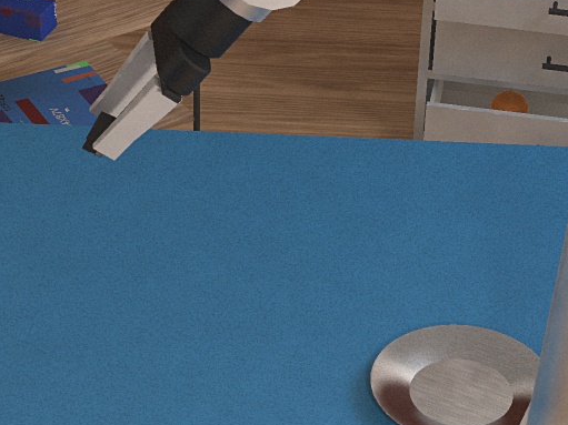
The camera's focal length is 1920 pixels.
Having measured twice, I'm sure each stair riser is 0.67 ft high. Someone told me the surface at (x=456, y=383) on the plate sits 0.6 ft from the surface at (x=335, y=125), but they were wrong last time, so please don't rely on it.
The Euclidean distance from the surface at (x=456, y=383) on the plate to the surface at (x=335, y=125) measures 5.6 ft.
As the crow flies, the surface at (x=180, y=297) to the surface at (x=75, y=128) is 1.2 ft.
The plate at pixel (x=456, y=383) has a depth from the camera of 6.4 ft.
